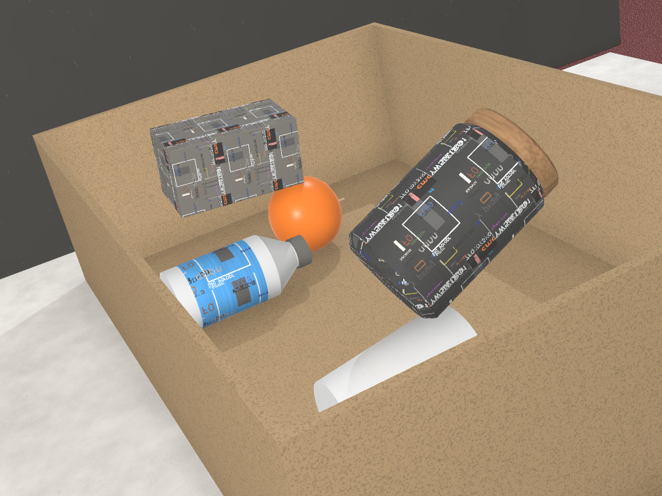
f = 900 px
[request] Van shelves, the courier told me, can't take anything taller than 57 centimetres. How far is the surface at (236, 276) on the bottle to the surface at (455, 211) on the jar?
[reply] 29.1 centimetres
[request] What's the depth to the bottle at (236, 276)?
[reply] 81.3 centimetres
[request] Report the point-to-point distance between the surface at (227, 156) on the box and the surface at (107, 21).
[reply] 44 centimetres
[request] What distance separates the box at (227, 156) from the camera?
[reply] 84.7 centimetres
